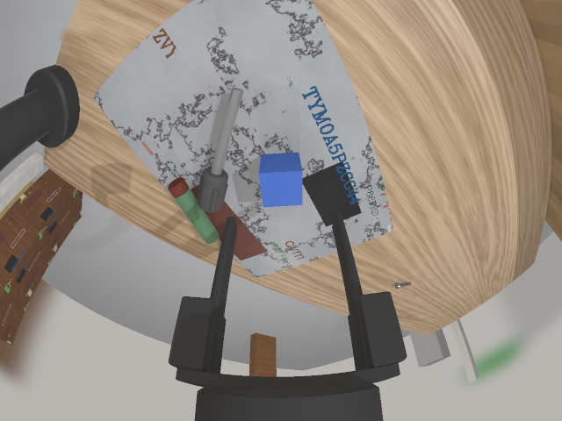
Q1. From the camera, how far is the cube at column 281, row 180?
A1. about 17 cm

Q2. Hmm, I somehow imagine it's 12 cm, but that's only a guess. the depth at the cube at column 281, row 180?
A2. about 17 cm

